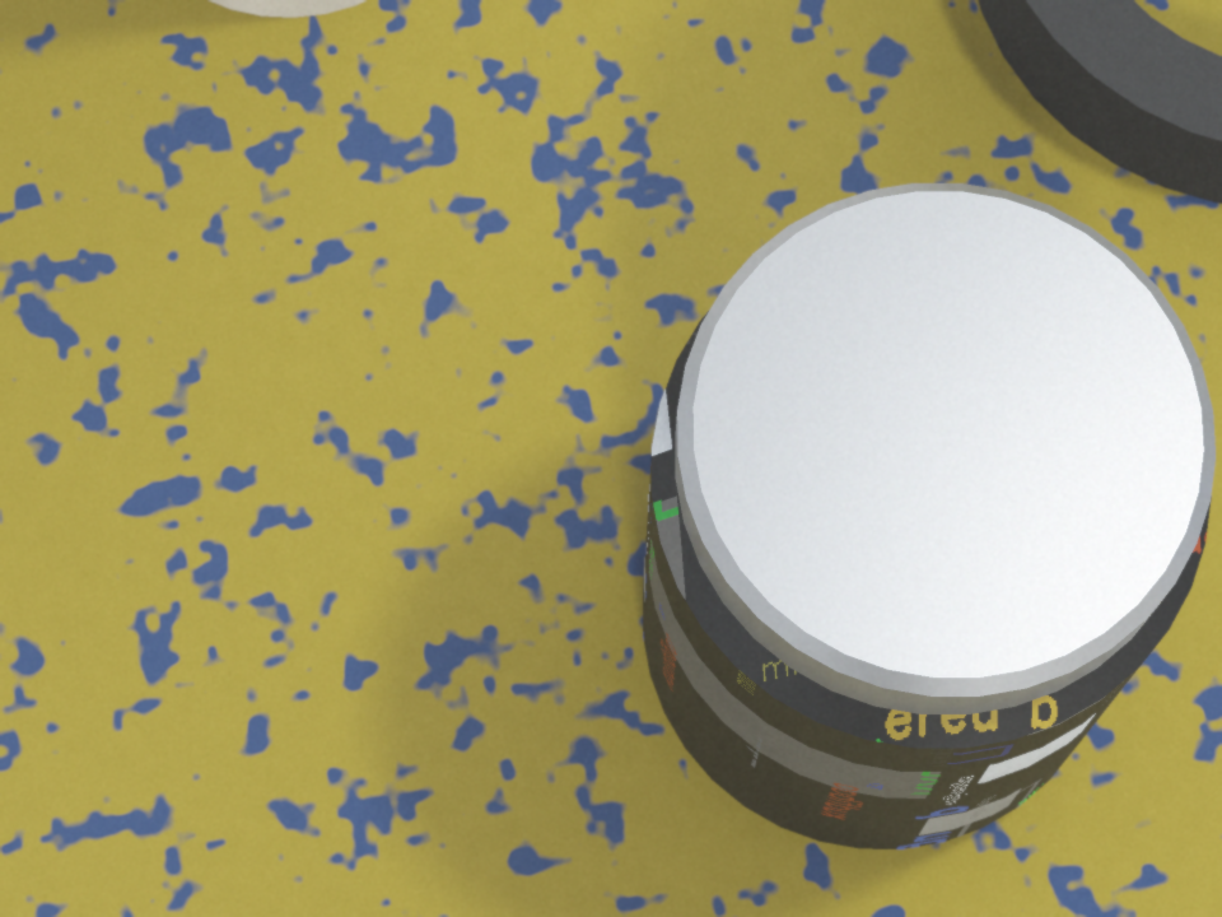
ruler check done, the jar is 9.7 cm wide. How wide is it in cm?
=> 9.7 cm
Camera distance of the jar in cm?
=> 49.3 cm
